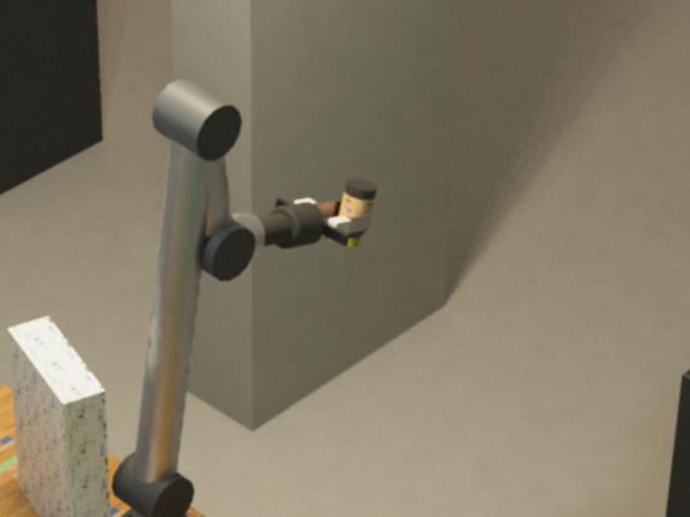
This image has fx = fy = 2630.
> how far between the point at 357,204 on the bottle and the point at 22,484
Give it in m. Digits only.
0.63
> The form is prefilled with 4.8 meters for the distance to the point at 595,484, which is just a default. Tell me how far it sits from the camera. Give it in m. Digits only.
4.82
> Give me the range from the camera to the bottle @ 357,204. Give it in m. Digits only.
3.64
